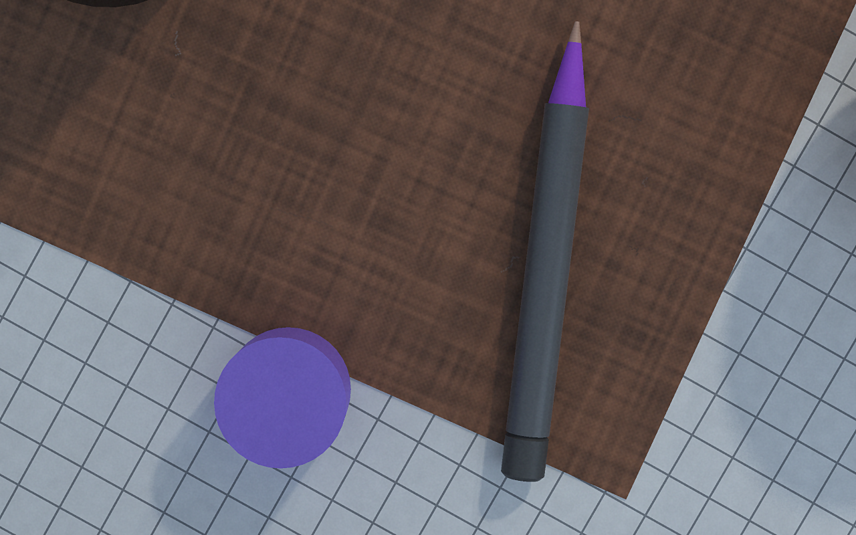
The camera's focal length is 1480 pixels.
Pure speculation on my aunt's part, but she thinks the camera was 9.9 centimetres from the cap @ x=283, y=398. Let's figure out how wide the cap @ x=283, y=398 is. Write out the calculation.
Distance ~ 35.1 cm
Edges: (234, 448), (334, 348)
Span in the image = sqrt((334 - 234)**2 + (448 - 348)**2) = 141 px
Real span = distance * span in the image / focal length = 35.1 * 141 / 1480 = 3.3 cm
